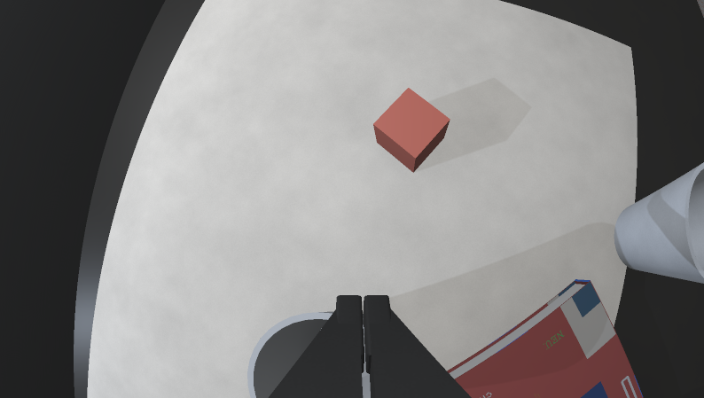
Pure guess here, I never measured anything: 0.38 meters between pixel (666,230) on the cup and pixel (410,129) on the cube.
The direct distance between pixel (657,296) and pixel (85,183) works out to 0.763 meters.
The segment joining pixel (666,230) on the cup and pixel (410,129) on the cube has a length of 0.165 meters.
